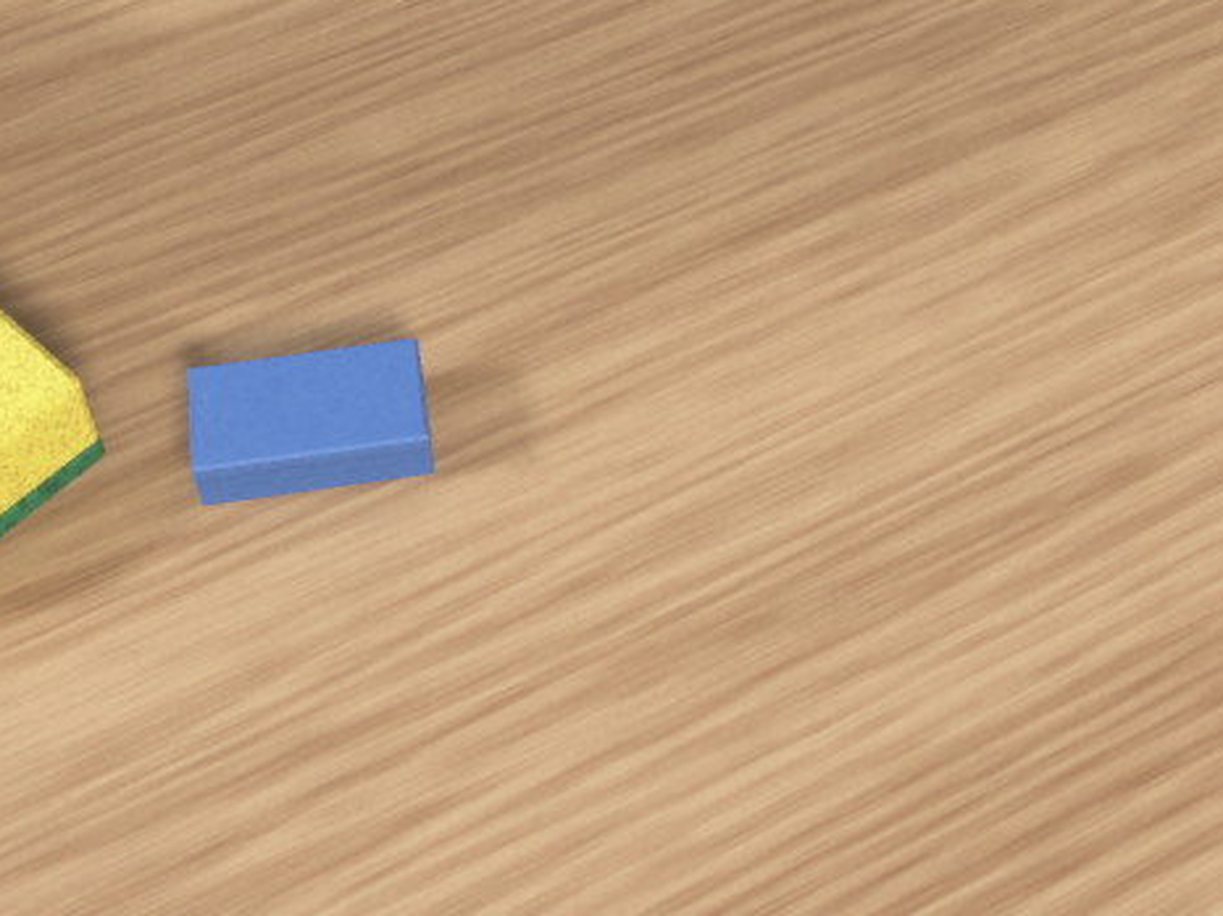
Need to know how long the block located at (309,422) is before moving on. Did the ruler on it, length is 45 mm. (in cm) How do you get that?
True size = 4.5 cm (given)
There's nothing to calculate: the length is 4.5 cm.
